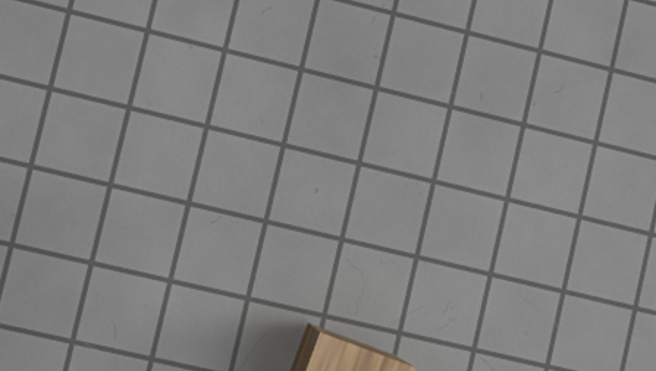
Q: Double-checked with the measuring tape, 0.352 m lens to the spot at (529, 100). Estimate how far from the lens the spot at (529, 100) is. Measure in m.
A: 0.352 m
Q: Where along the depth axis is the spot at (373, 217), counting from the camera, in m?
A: 0.341 m
